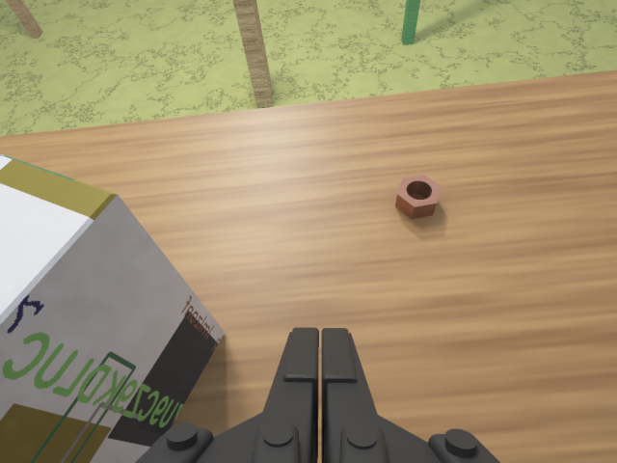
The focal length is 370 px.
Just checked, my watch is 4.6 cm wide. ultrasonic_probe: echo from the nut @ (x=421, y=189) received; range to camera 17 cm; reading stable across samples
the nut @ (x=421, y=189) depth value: 17 cm
